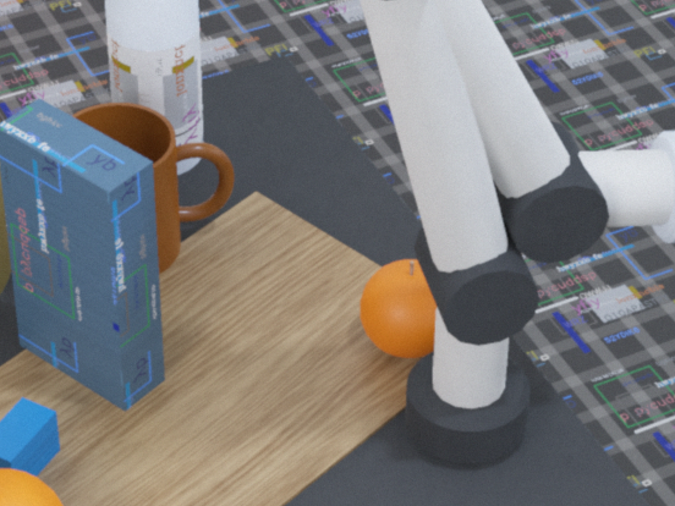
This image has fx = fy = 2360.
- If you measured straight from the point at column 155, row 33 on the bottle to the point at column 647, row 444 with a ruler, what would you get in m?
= 1.3
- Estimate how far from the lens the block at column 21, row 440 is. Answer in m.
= 1.4
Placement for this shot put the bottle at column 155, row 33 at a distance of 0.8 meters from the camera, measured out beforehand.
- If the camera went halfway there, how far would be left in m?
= 0.4
